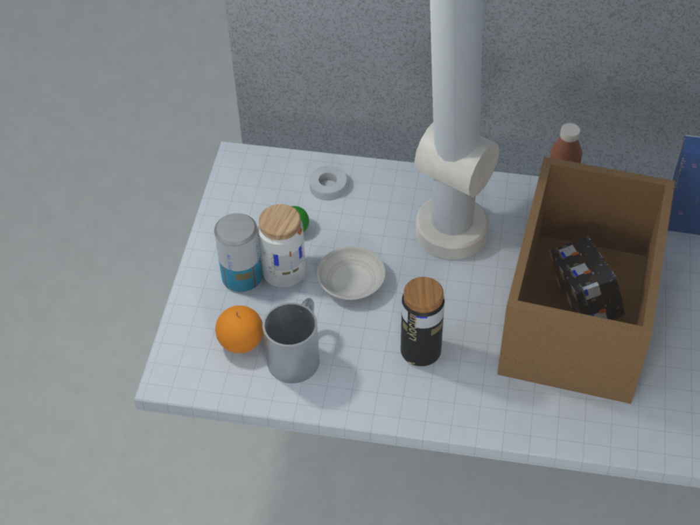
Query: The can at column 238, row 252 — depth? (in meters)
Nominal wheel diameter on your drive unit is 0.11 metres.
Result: 1.83 metres
